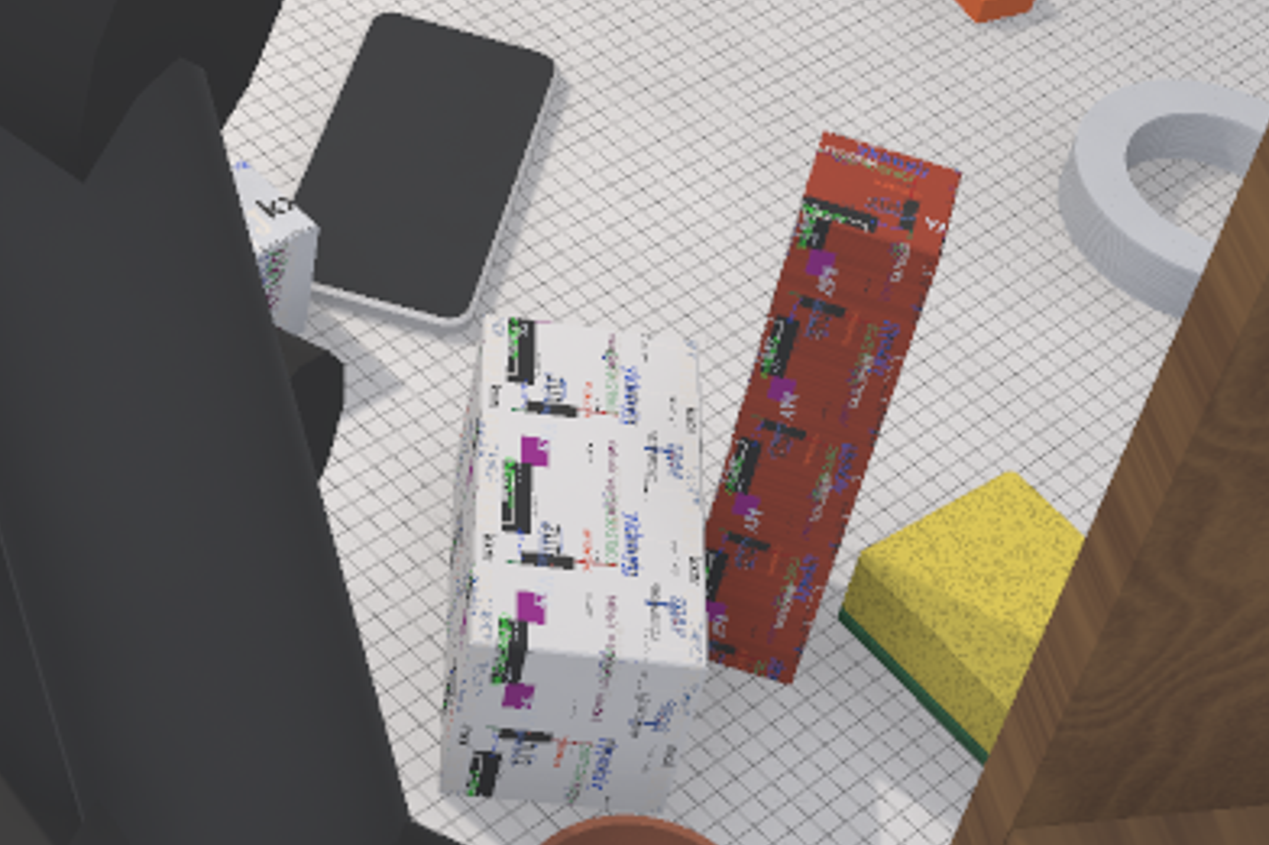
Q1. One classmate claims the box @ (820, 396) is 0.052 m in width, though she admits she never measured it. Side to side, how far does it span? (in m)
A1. 0.04 m

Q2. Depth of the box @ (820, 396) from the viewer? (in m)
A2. 0.829 m

